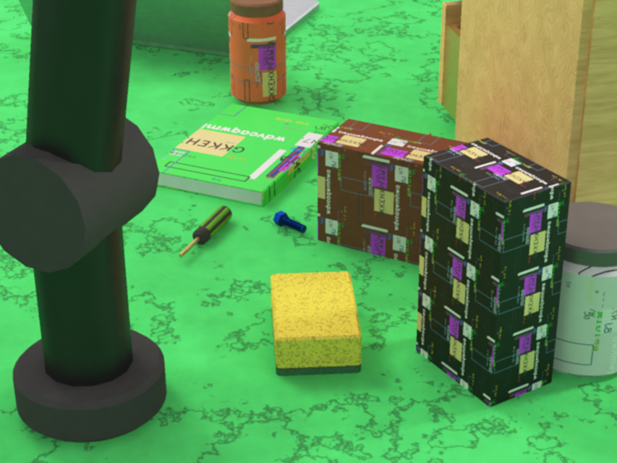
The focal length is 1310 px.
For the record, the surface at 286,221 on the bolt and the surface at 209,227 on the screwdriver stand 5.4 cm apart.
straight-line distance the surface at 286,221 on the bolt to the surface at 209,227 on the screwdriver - 5.4 cm
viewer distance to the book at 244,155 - 97 cm
